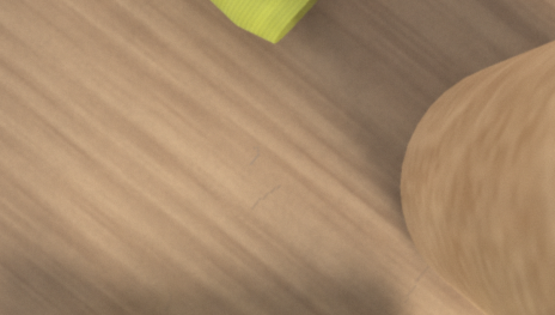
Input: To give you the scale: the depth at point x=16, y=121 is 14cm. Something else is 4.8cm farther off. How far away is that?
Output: 18.8cm.
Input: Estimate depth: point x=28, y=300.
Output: ~14cm.
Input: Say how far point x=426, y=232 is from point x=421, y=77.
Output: ~3.5cm.
